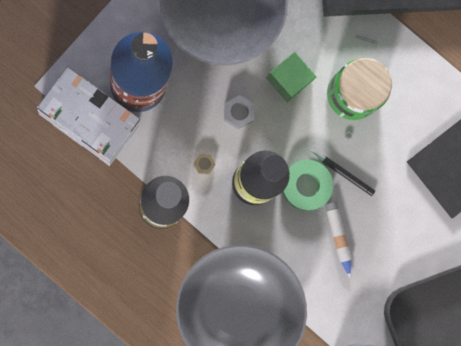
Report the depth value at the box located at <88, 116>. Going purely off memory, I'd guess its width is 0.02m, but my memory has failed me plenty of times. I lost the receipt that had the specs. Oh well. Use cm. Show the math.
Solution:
Actual size ≈ 7.2 cm
Opposite edges: (72, 138), (104, 93)
Size in pixels = √((104 - 72)² + (138 - 93)²) = 55 px
Focal length ≈ 1390 px
Depth = focal length × actual size / size in pixels = 1390 × 7.2 / 55 = 182.0 cm
